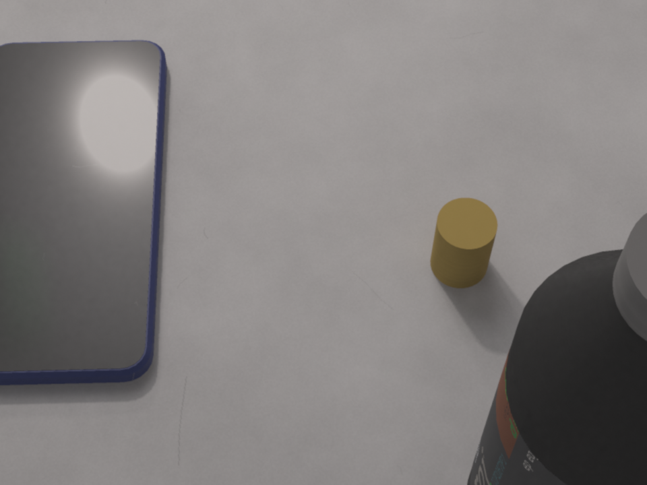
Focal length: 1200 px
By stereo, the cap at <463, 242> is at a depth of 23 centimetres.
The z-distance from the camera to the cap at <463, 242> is 23 centimetres.
